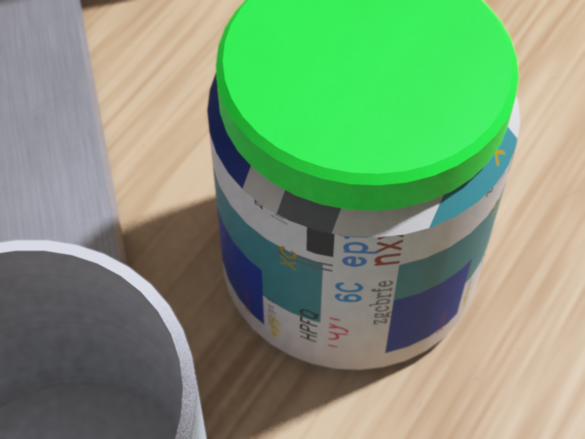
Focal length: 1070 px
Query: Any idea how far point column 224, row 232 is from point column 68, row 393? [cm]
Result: 7.2
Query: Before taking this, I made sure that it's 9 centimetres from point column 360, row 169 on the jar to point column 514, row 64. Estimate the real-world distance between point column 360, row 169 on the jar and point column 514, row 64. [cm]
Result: 9
